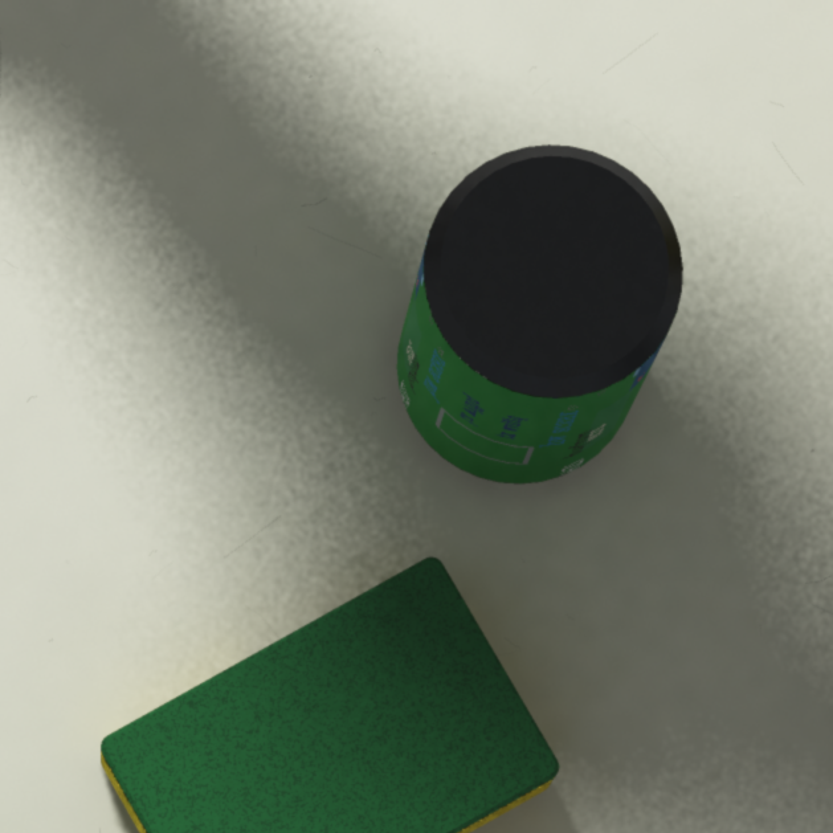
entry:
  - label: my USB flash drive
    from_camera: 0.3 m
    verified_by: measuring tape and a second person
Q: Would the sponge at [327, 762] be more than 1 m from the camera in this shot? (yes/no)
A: Yes
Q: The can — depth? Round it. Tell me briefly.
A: The depth is 1.3 m.
